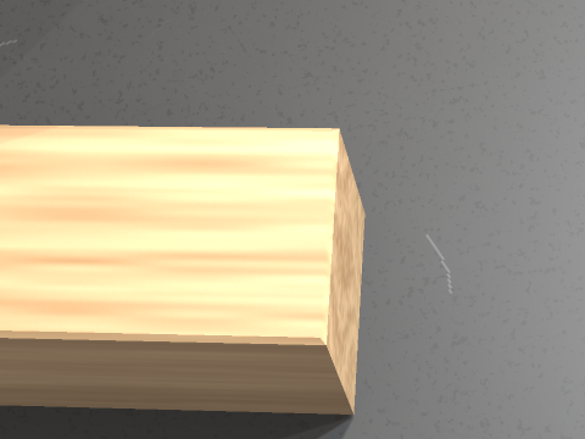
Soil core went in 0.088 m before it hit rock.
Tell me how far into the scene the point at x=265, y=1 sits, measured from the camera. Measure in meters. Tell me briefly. The depth is 0.702 m.
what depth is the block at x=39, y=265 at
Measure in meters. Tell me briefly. Close to 0.615 m.
